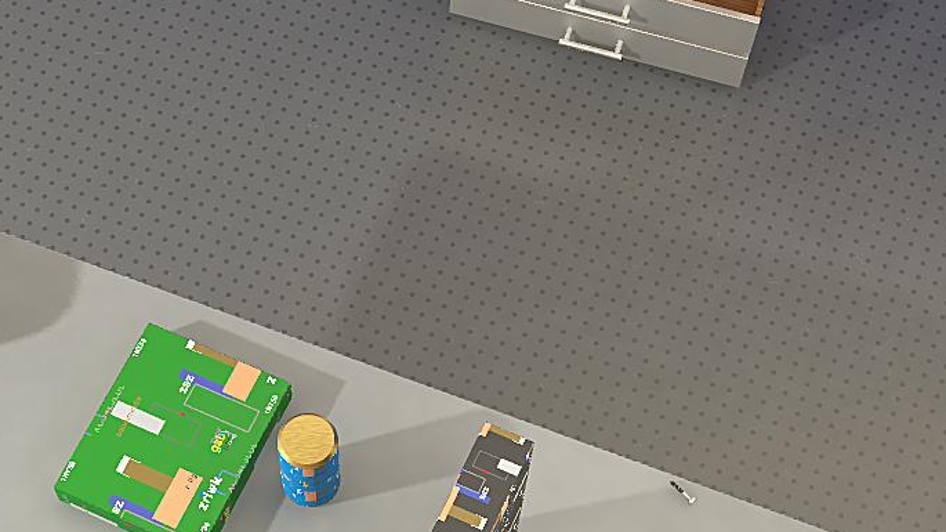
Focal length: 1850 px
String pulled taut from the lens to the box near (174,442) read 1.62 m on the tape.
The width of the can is 0.05 m.
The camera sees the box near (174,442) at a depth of 1.62 m.
